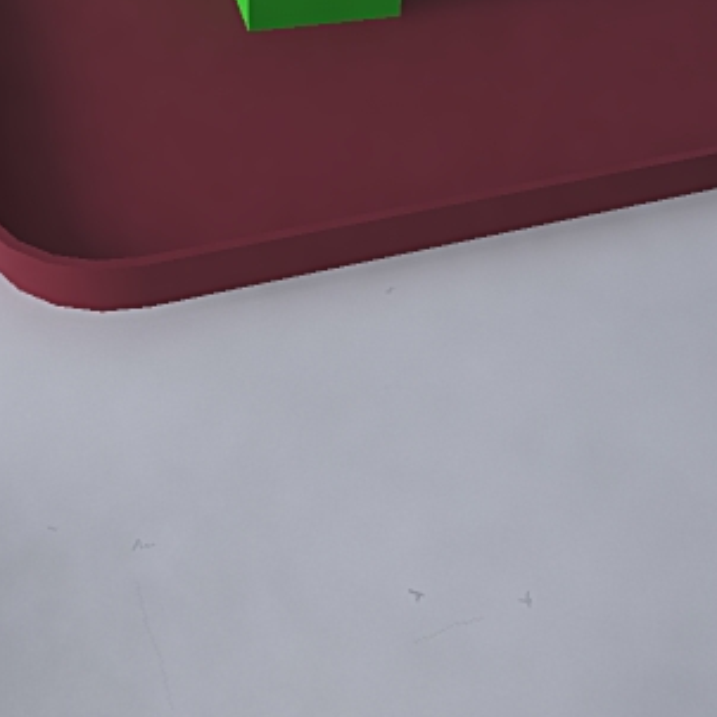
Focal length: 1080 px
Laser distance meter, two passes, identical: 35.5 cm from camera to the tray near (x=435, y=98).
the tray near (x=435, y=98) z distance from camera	35.5 cm
